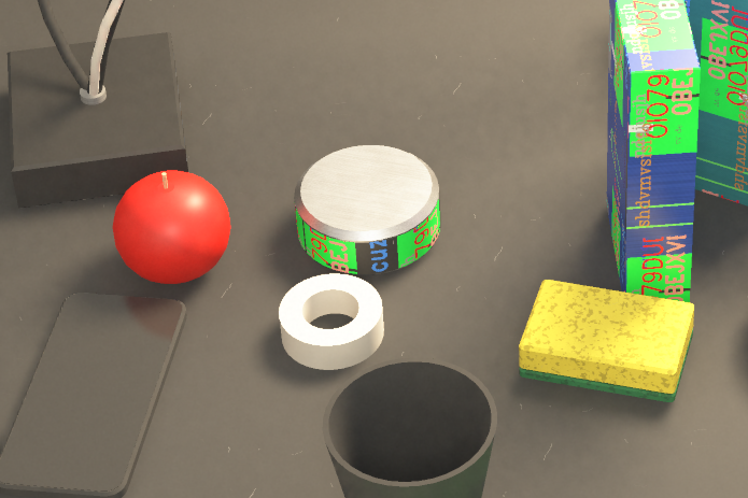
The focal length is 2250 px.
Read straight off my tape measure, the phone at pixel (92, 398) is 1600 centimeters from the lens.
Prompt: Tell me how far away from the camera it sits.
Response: 1600 centimeters can't be right. It looks like about 122.5 centimeters.

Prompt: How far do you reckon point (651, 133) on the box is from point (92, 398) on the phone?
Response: About 33.7 centimeters.

